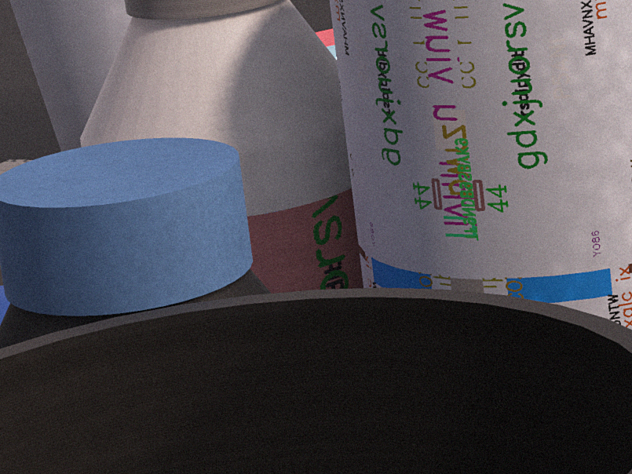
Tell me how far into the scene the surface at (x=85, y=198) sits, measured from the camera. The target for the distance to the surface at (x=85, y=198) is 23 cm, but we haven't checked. Roughly 28.5 cm
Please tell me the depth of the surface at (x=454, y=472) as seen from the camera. Roughly 25.9 cm
